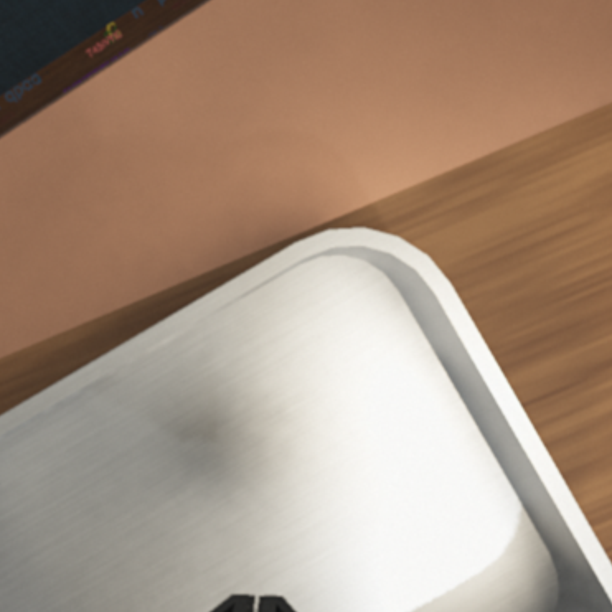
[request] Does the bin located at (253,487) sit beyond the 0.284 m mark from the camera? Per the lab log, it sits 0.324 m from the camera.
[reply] yes
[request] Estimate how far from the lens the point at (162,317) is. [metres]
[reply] 0.324 m
